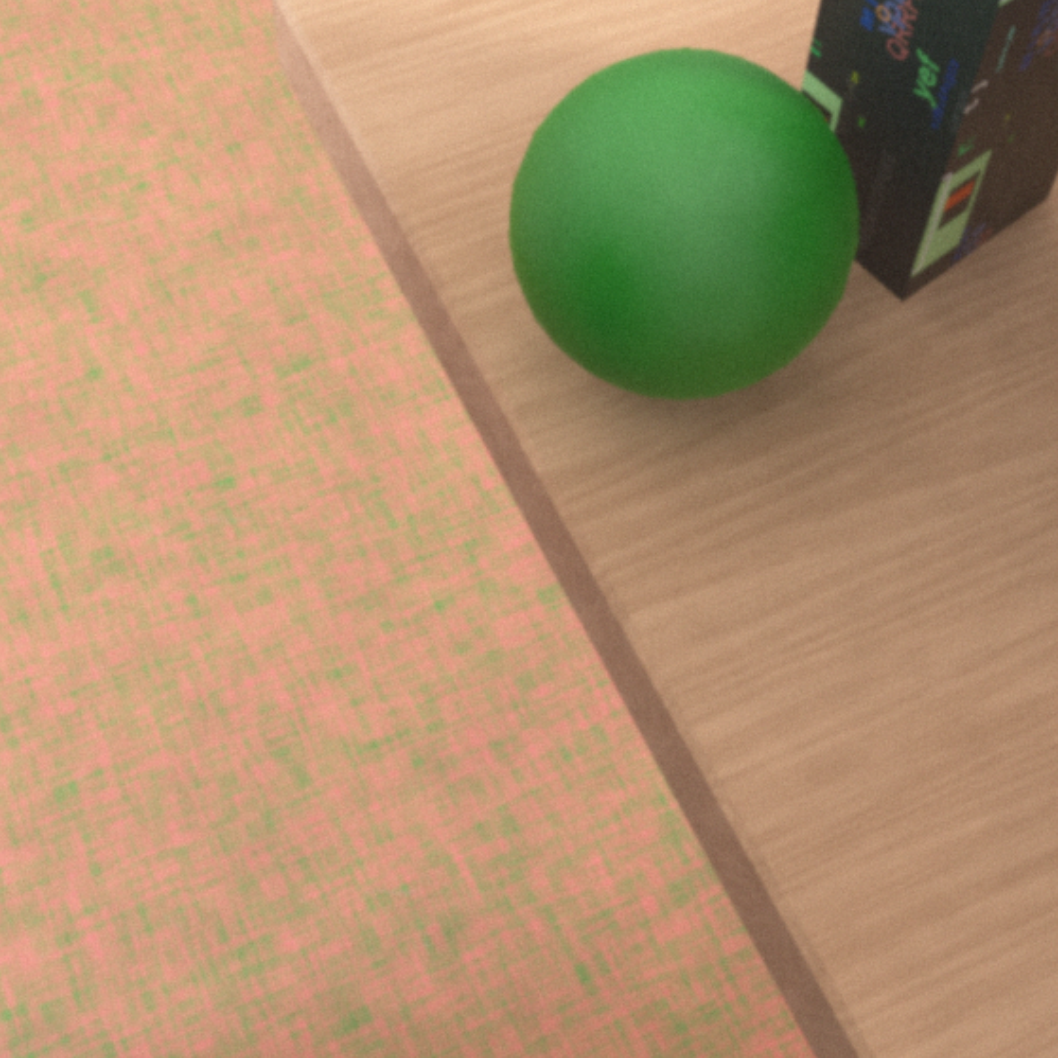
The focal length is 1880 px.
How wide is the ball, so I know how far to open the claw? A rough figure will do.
~7 cm
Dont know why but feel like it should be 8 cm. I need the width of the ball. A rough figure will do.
~7 cm
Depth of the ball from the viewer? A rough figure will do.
~34 cm
